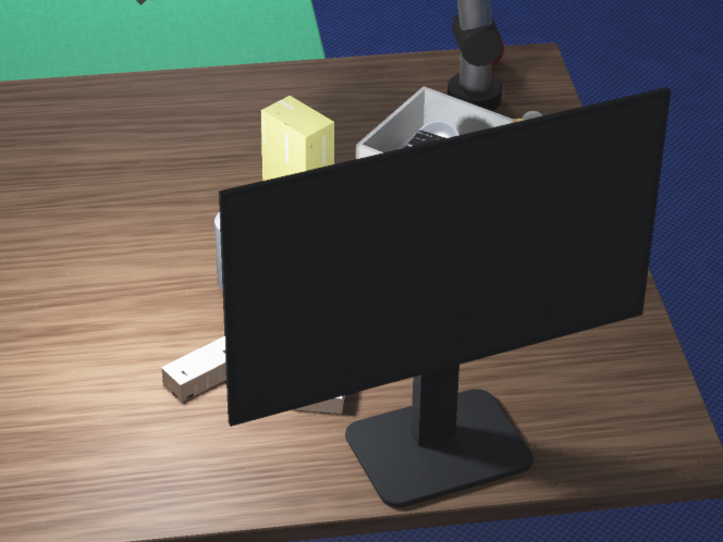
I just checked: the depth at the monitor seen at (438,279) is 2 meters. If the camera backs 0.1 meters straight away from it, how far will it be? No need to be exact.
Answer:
It works out to 2.1 meters.
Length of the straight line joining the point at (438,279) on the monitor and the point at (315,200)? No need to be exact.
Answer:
Straight line: 0.2 meters.
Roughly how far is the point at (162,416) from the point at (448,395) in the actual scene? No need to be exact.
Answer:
Straight line: 0.3 meters.
